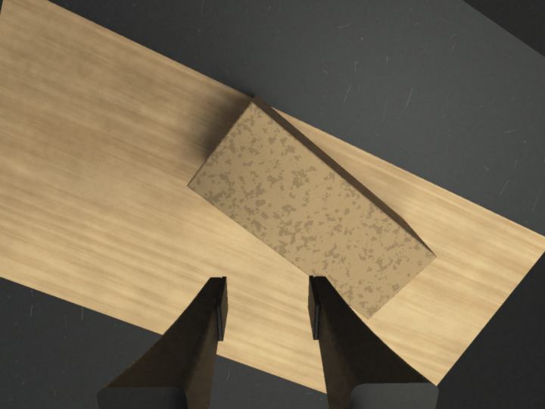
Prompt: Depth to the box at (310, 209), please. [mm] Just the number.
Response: 239

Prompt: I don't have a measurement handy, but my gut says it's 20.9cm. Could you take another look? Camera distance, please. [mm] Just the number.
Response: 239

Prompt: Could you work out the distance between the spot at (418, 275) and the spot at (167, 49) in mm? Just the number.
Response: 287

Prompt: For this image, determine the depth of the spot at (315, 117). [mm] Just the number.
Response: 288

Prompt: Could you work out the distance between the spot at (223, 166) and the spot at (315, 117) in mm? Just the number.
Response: 98

